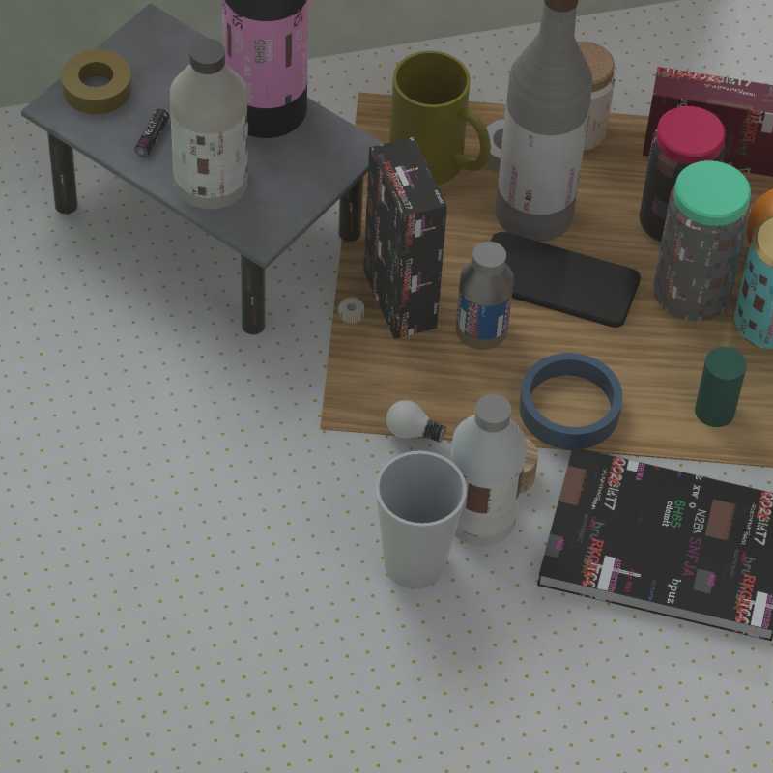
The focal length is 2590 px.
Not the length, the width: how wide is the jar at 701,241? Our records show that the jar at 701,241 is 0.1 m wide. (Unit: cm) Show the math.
Actual size = 10.0 cm, as given
So the width is 10.0 cm.
